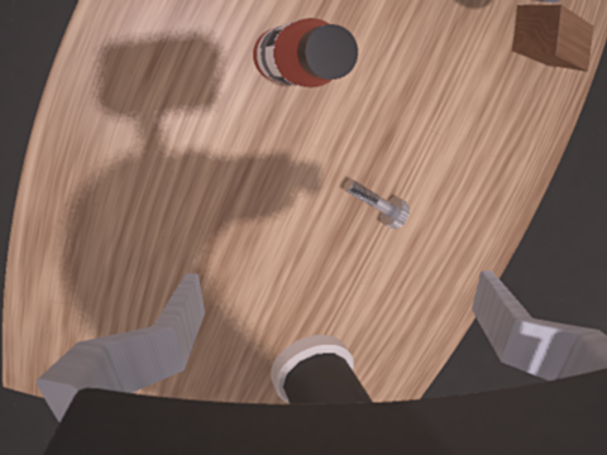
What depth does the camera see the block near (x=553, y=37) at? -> 28cm from the camera.
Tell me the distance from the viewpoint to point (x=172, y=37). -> 24cm from the camera.
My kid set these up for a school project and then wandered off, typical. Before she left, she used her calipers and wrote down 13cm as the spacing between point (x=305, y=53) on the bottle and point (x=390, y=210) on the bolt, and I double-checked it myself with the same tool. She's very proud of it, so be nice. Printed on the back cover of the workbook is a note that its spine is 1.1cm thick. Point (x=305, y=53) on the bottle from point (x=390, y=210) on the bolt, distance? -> 13cm
